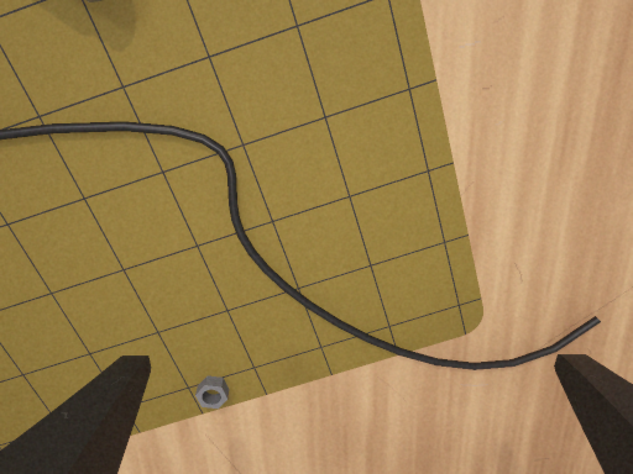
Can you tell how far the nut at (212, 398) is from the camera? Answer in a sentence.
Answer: The range from the camera to the nut at (212, 398) is 216 mm.
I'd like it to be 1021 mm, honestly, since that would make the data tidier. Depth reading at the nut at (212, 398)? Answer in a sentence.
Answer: The z-distance from the camera to the nut at (212, 398) is 216 mm.
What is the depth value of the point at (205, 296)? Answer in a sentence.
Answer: Seen from the camera, the point at (205, 296) lies at a depth of 198 mm.
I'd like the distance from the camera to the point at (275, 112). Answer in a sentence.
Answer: The distance from the camera to the point at (275, 112) is 171 mm.
